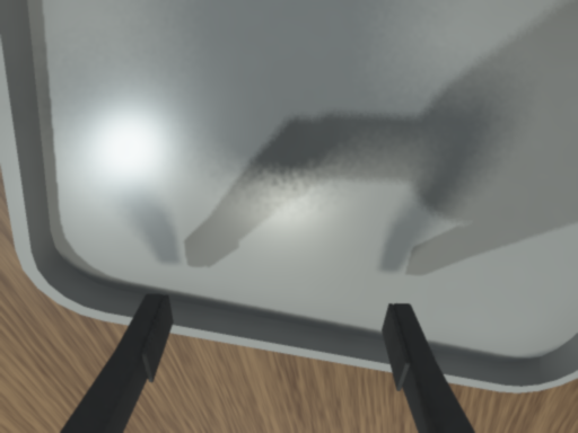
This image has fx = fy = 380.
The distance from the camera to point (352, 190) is 0.151 m.
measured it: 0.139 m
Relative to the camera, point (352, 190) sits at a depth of 0.139 m.
